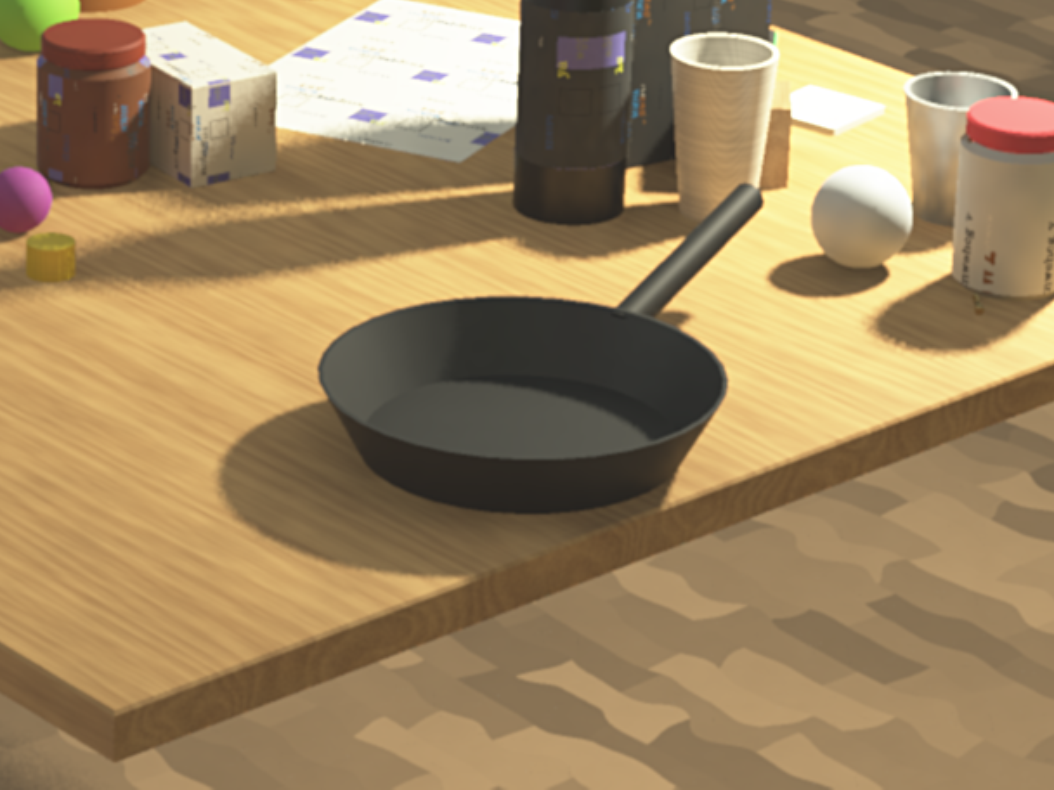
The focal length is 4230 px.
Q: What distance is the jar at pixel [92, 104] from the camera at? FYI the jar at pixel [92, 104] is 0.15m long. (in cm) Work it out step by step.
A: True span ≈ 15.0 cm (from the question)
Opposite edges: (93, 18), (93, 189)
Apparent span = 189 - 18 = 171 px
Depth = focal length * true span / apparent span = 4230 * 15.0 / 171 = 371.1 cm
